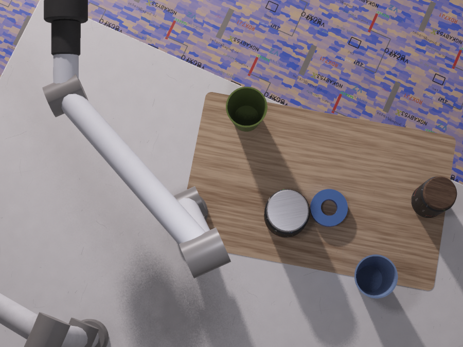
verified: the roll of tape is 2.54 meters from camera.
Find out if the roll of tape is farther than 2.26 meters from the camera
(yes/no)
Yes
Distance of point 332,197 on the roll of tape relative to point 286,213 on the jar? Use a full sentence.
A string stretched from point 286,213 on the jar to point 332,197 on the roll of tape would measure 0.15 meters.
